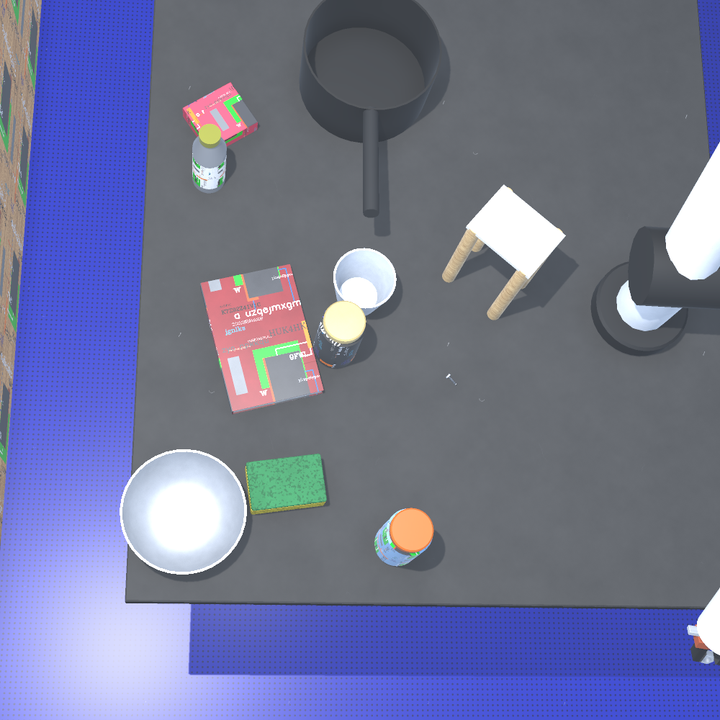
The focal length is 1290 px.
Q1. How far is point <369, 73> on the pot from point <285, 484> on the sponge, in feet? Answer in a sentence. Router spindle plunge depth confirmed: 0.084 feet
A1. The distance is about 2.1 feet.

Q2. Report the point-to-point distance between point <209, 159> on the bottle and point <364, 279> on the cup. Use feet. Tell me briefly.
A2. 0.9 feet or so.

